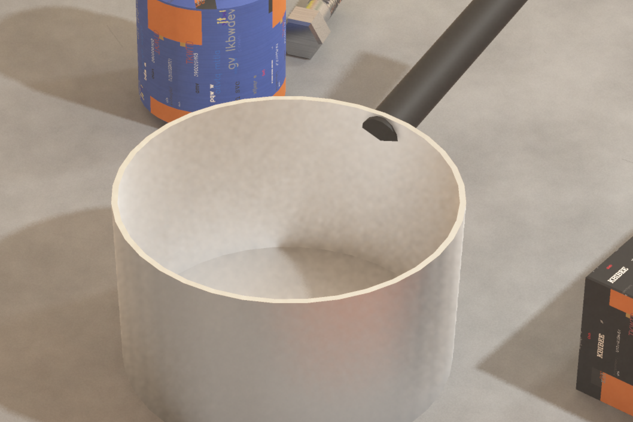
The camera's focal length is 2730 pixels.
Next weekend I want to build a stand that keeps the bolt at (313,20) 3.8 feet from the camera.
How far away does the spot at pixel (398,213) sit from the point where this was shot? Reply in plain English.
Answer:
The depth is 4.6 feet.
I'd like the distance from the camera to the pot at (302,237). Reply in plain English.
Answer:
The pot at (302,237) sits about 4.7 feet away.
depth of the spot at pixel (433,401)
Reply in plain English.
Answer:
I'd say 4.4 feet.
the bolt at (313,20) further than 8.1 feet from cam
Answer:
no
